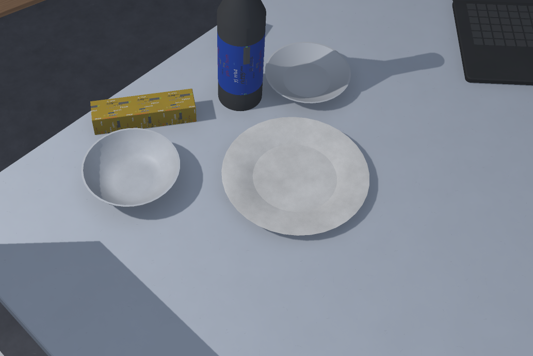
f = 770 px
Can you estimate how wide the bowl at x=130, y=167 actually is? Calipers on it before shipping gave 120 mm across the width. 120 mm.
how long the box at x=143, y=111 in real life About 133 mm.
